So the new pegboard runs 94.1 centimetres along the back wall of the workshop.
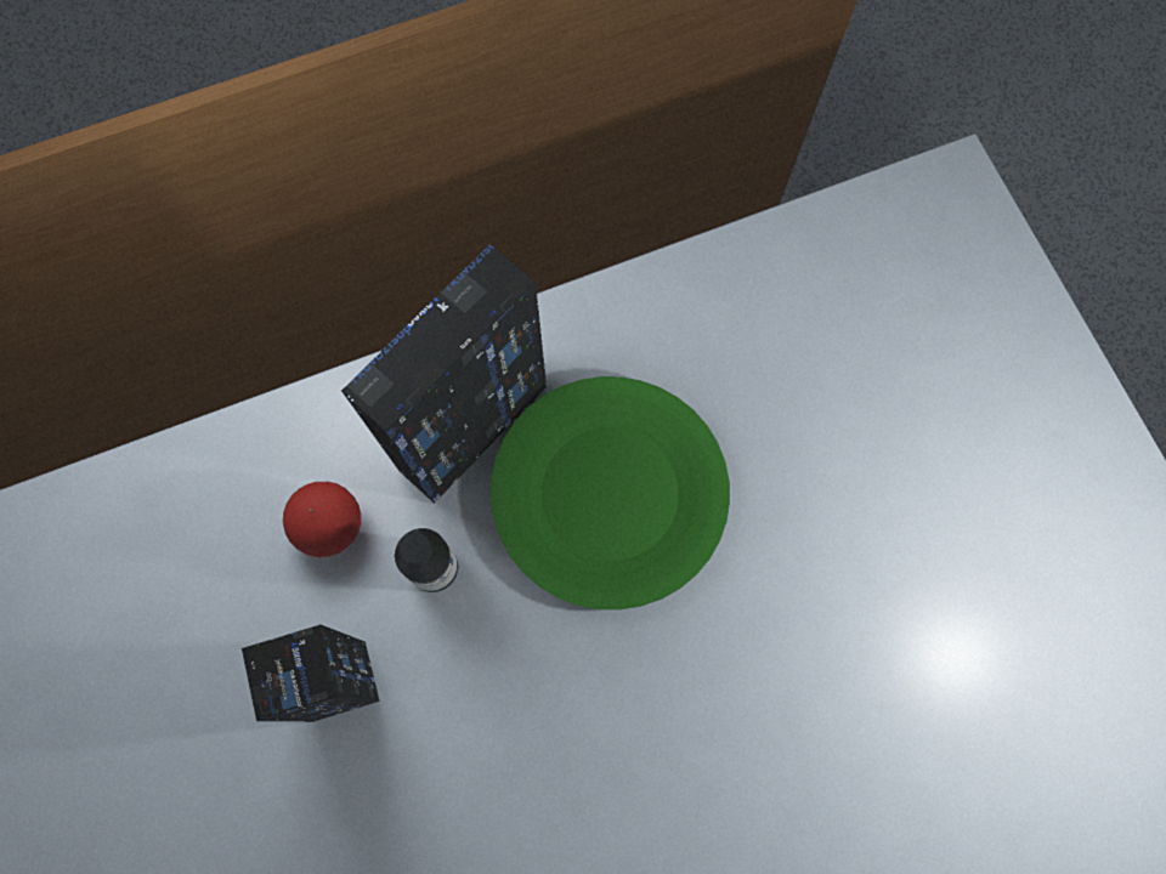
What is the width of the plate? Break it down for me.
Distance ≈ 111.9 cm
Edges: (491, 493), (729, 493)
Size in the image = 729 - 491 = 238 px
Focal length ≈ 1000 px
Actual size = distance × size in the image / focal length = 111.9 × 238 / 1000 = 26.6 cm
